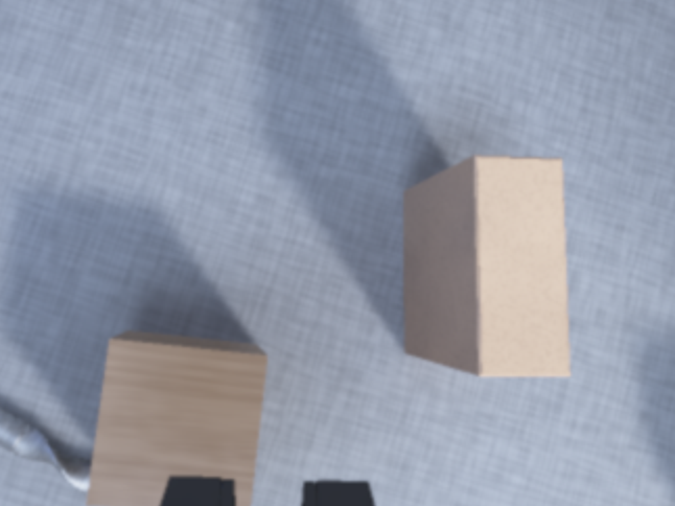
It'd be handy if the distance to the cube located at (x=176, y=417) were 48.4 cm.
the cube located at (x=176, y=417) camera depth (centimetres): 20.8
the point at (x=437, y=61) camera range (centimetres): 28.2
